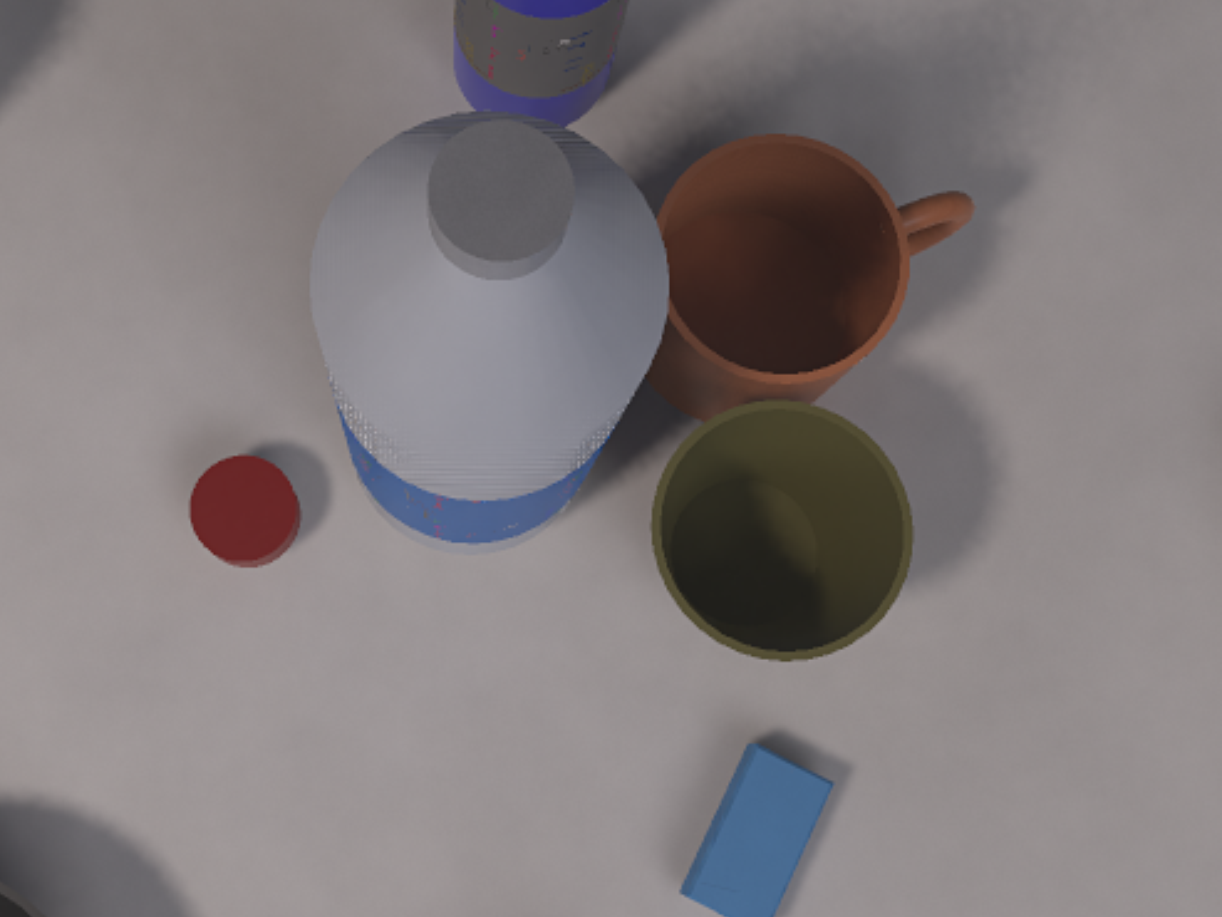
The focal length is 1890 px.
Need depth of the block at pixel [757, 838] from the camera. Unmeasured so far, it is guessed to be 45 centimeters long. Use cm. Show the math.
Real size: about 5.7 cm
Endpoints: (721, 914), (792, 761)
Size in pixels = sqrt((792 - 721)^2 + (914 - 761)^2) = 169 px
Distance from the camera = focal length * real size / size in pixels = 1890 * 5.7 / 169 = 63.7 cm
